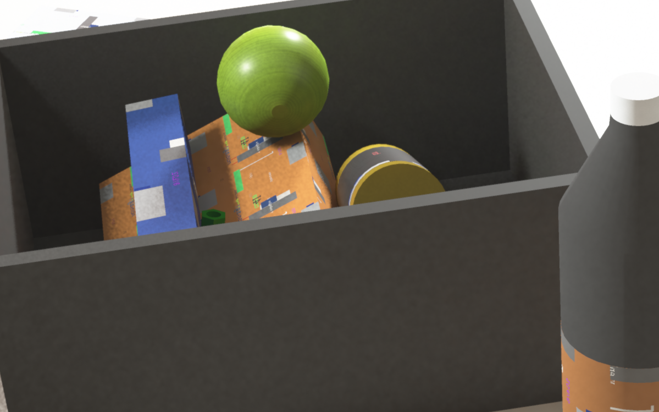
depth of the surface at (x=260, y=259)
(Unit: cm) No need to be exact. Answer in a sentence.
It's roughly 128 centimeters from the lens.
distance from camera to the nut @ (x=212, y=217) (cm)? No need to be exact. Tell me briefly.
About 140 centimeters.
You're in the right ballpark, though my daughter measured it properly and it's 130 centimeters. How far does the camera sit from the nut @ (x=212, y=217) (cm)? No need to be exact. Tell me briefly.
130 centimeters.
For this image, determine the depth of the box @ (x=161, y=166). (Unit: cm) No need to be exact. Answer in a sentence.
It's 131 centimeters away.
